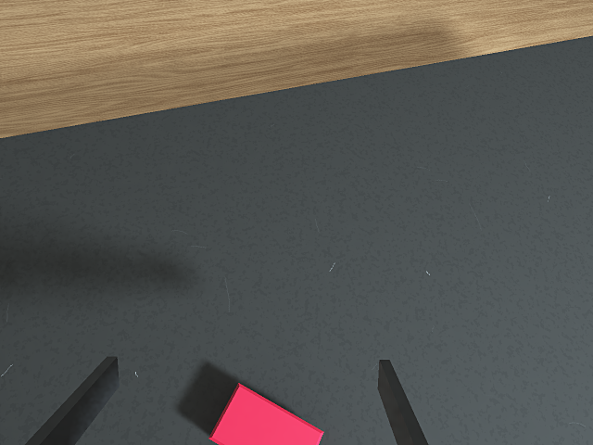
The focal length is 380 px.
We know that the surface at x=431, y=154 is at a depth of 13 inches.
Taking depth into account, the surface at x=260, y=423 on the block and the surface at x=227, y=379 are 1.5 inches apart.
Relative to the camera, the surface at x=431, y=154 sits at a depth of 13 inches.
